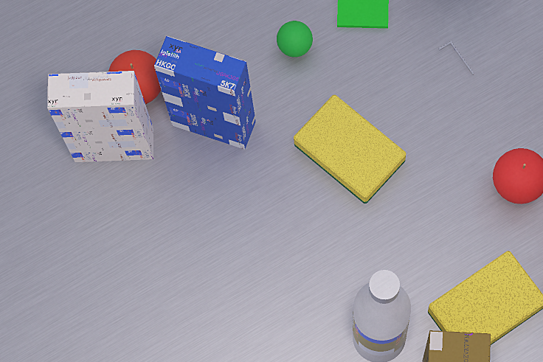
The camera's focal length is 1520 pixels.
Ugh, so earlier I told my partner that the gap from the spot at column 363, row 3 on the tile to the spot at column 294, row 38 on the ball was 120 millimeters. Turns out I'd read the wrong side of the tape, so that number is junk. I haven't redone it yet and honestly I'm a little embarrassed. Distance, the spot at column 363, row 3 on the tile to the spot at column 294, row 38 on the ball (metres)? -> 0.11 metres
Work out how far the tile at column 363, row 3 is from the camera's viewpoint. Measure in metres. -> 1.82 metres
